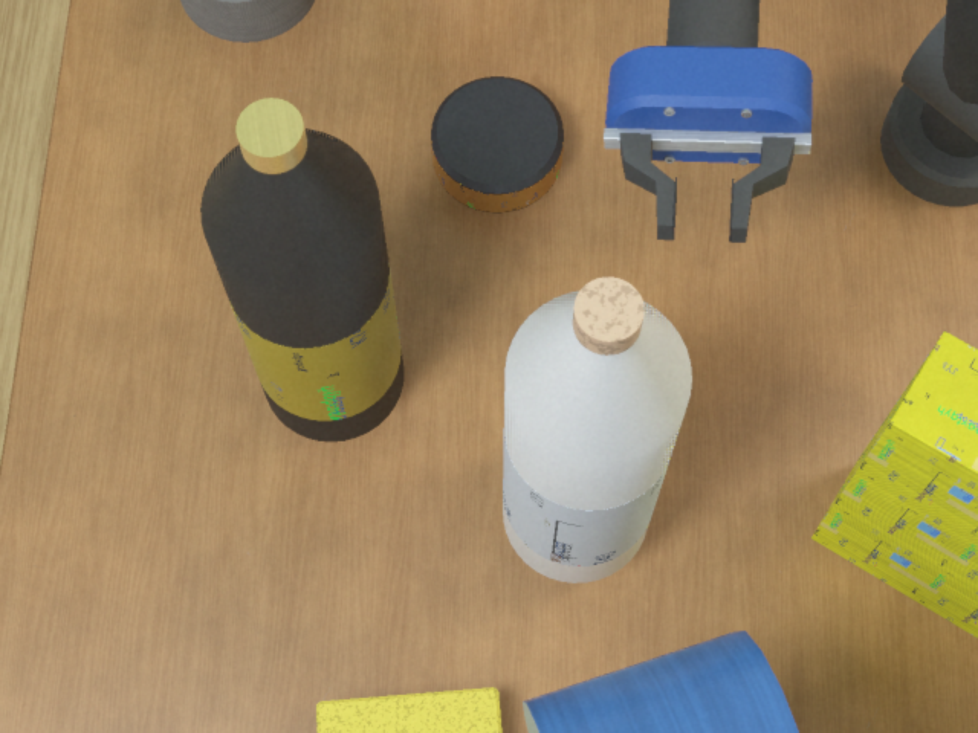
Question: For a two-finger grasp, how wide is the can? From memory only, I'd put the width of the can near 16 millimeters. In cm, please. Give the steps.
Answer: Distance from the camera ≈ 104.1 cm
Edge pixels: (431, 144), (563, 144)
Apparent size = 563 − 431 = 132 px
Focal length ≈ 1640 px
Physical size = distance from the camera × apparent size ÷ focal length = 104.1 × 132 ÷ 1640 = 8.4 cm
